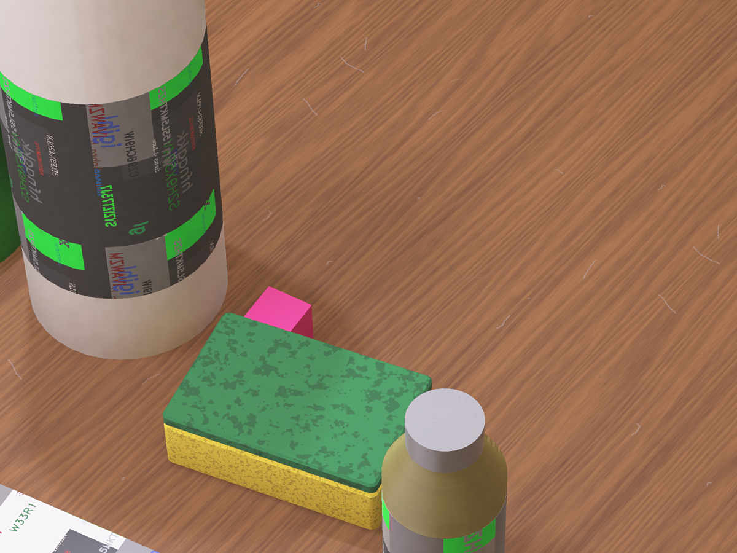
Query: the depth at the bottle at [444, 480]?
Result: ~98.8 cm
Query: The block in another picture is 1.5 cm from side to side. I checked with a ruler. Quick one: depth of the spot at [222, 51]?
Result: ~127.1 cm
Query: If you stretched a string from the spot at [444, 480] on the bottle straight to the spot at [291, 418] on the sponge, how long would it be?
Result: ~11.1 cm
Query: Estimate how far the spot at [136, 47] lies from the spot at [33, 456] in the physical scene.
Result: ~19.7 cm
